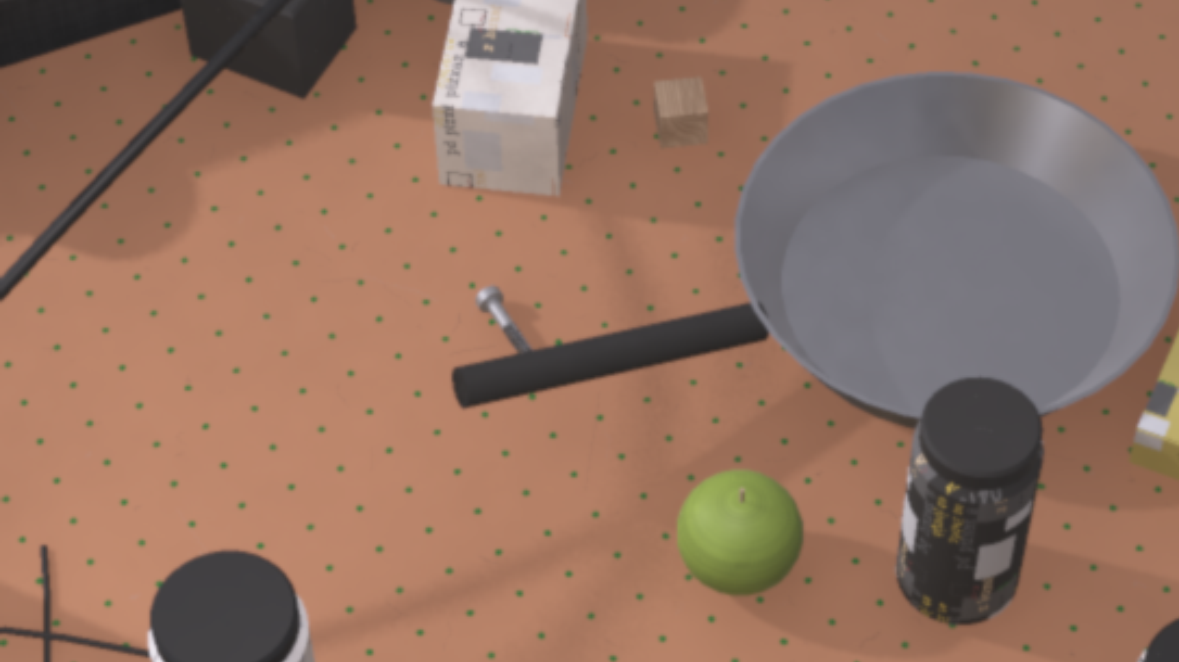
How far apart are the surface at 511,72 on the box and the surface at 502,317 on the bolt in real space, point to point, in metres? About 0.14 m
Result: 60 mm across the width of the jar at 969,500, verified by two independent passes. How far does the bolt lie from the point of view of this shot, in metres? About 1.55 m
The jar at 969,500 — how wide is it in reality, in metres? 0.06 m
